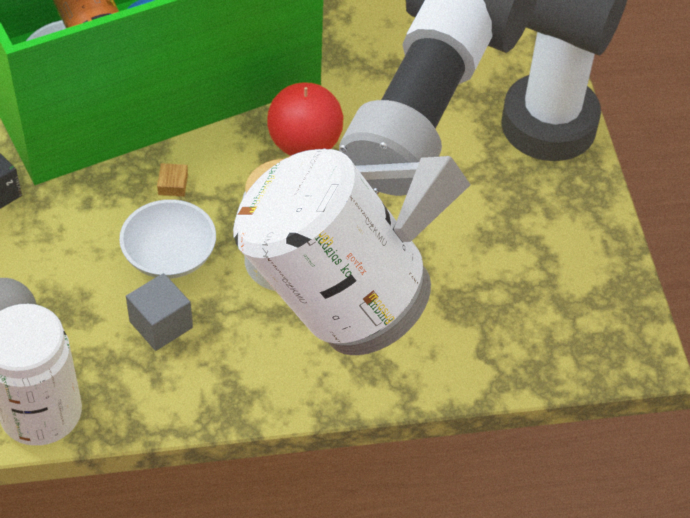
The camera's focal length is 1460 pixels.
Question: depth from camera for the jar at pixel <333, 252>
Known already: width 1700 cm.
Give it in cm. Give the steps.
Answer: 1700 cm can't be right, so I'll go by the picture.
Physical span ≈ 8.5 cm
Edges: (281, 296), (388, 210)
Span in the image = √((388 - 281)² + (296 - 210)²) = 137 px
Distance from the camera = focal length · physical span / span in the image = 1460 · 8.5 / 137 = 90.6 cm
